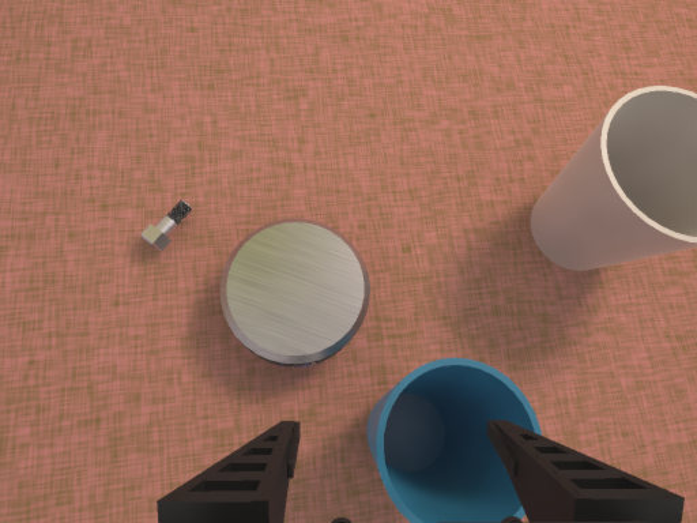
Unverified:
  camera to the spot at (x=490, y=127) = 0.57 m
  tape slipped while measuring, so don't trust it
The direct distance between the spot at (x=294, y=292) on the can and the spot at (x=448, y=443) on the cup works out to 0.125 m.
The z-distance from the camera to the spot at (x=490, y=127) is 0.348 m.
